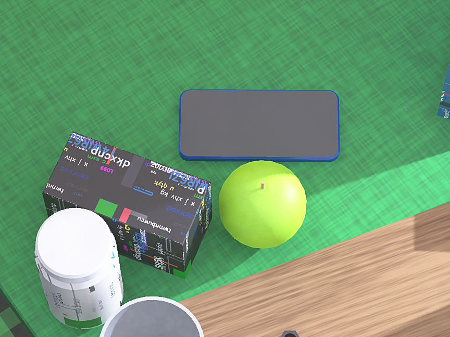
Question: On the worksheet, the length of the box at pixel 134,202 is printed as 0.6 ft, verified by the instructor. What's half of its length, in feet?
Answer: 0.3 ft

